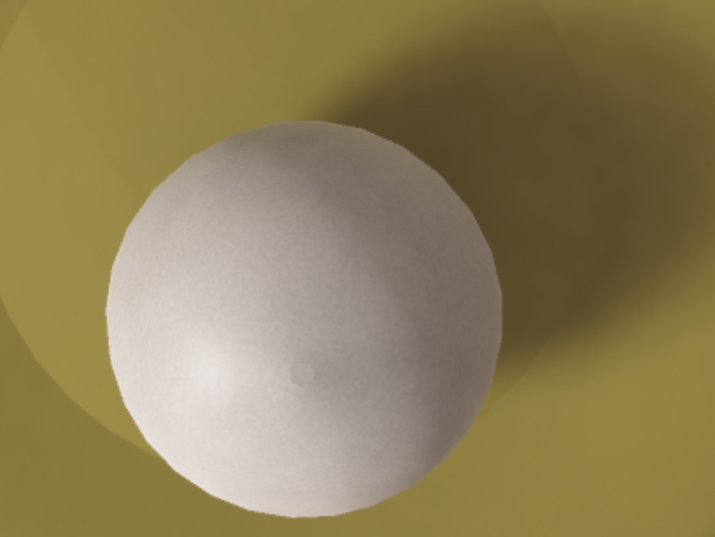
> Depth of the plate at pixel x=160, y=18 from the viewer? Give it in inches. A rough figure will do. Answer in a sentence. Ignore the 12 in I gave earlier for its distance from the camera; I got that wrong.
Seen from the camera, the plate at pixel x=160, y=18 lies at a depth of 9 in.
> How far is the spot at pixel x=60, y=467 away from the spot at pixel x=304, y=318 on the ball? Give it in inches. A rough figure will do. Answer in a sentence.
Between the spot at pixel x=304, y=318 on the ball and the spot at pixel x=60, y=467, the distance is 4 in.
